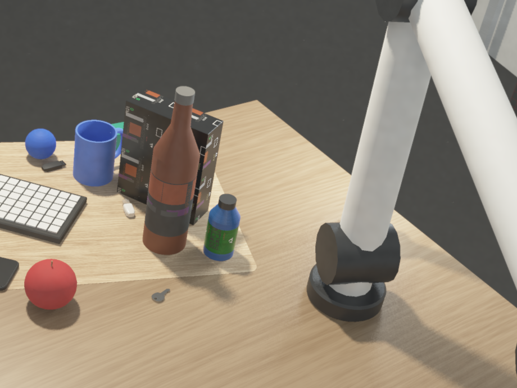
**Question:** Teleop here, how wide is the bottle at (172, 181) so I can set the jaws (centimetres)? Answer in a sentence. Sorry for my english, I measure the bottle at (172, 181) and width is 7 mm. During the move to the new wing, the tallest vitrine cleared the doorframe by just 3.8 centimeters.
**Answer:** About 7 centimeters, going by the photo. Is 7 mm a typo?

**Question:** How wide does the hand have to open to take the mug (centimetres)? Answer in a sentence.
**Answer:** I'd estimate 8 centimeters.

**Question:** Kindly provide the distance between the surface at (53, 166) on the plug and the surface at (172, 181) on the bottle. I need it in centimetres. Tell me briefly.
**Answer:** Straight line: 33 centimeters.

